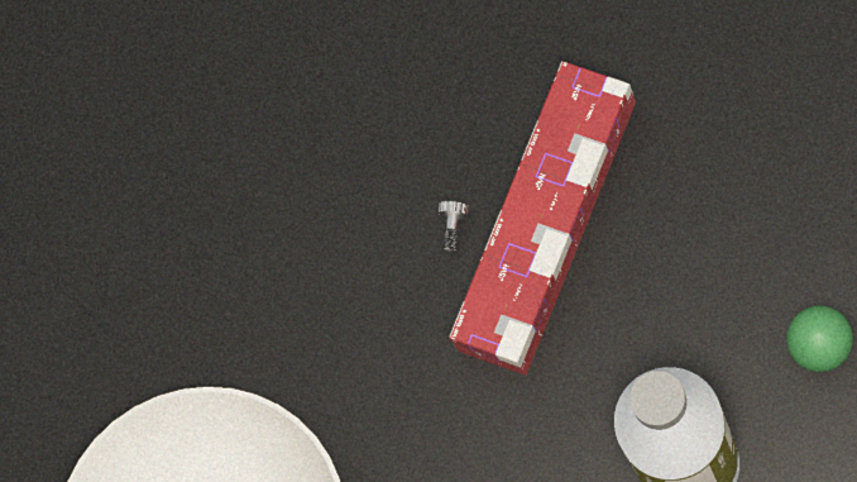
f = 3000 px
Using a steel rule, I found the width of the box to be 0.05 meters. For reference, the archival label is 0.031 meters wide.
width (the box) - 0.05 meters.
